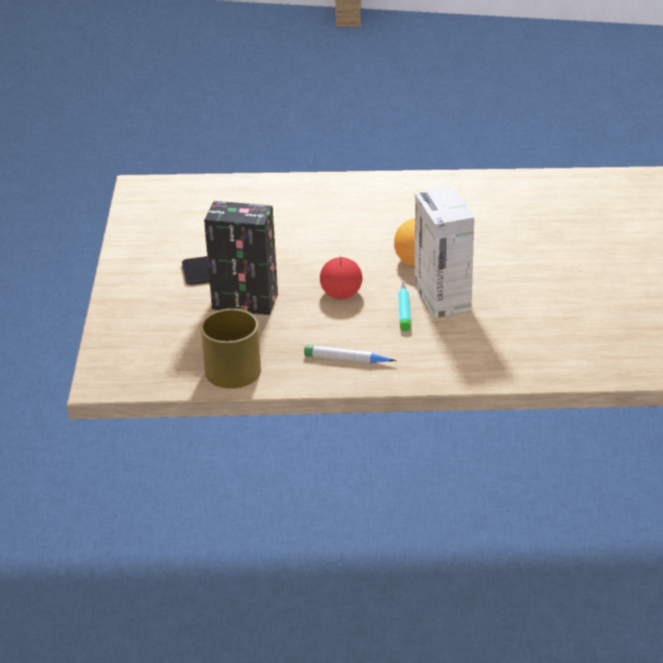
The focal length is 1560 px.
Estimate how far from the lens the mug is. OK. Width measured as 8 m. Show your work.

8 m can't be right, so I'll go by the picture.
Actual size ~ 8.0 cm
Endpoints: (202, 351), (259, 345)
Size in pixels = sqrt((259 - 202)**2 + (351 - 345)**2) = 57 px
Distance from the camera = focal length * actual size / size in pixels = 1560 * 8.0 / 57 = 218.9 cm
